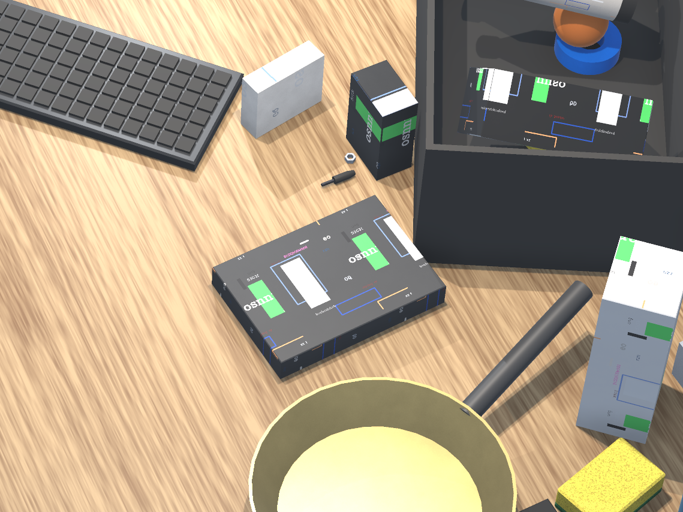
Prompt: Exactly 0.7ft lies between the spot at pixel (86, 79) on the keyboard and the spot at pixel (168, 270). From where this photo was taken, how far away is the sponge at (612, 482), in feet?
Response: approximately 7.2ft

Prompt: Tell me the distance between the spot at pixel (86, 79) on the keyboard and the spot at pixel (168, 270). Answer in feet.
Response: 0.7ft

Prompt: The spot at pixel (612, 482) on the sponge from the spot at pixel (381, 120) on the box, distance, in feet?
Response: approximately 1.2ft

